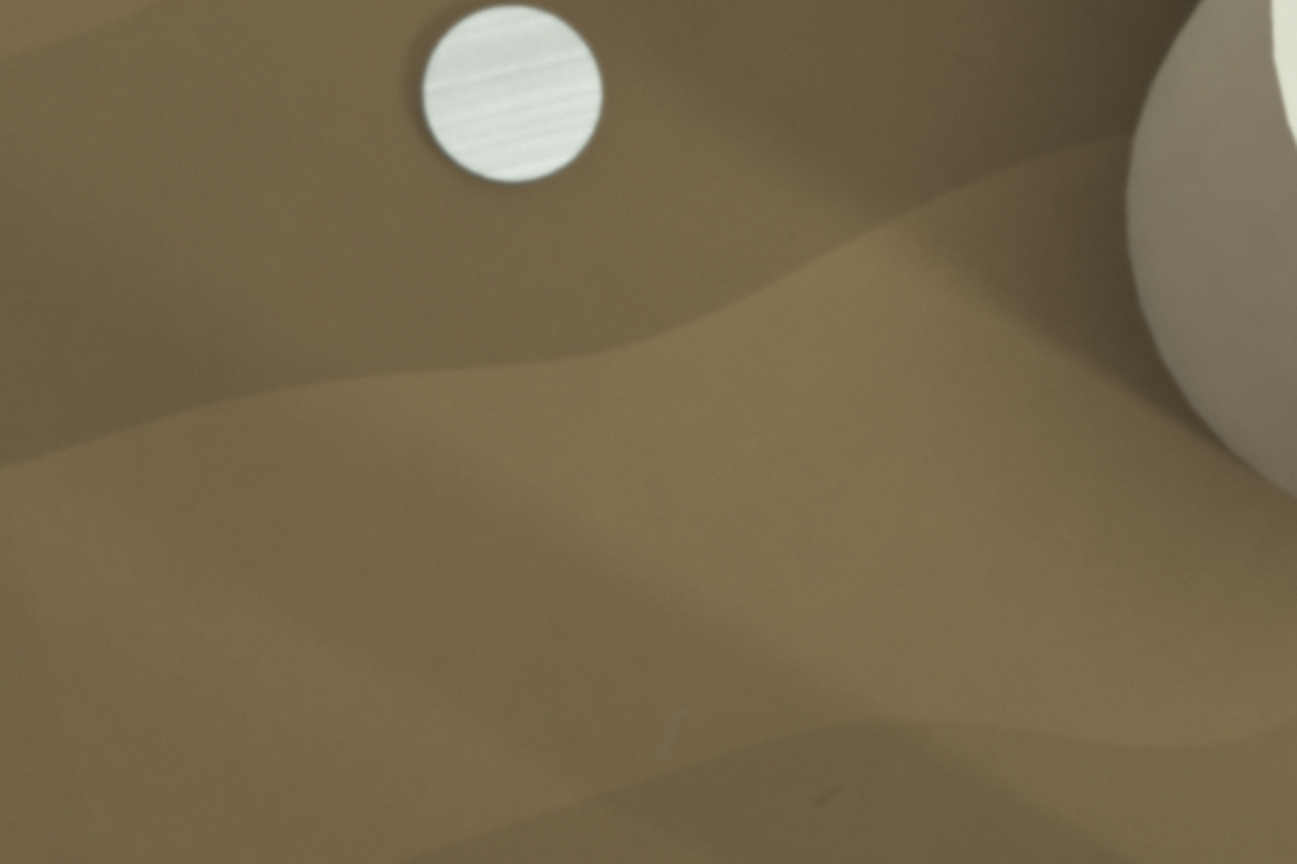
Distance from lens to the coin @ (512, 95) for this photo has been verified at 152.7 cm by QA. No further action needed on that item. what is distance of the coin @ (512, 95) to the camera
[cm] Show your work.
Depth ≈ 152.7 cm (given)
Answer: 152.7 cm
